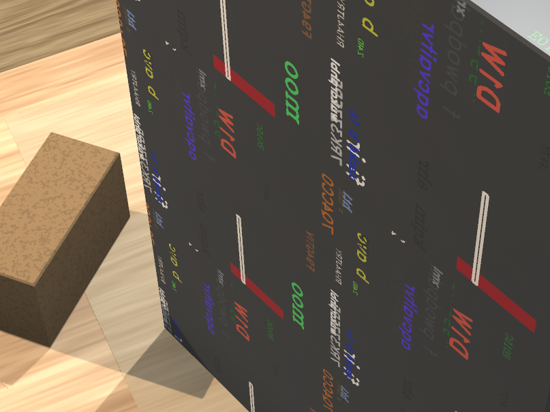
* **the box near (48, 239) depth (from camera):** 64.1 cm
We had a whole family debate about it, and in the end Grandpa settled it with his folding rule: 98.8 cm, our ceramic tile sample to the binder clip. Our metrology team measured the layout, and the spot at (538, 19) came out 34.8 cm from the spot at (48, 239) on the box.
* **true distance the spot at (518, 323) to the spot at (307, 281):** 11.8 cm
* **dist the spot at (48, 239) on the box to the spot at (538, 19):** 34.8 cm
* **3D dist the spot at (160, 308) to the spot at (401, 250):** 25.3 cm
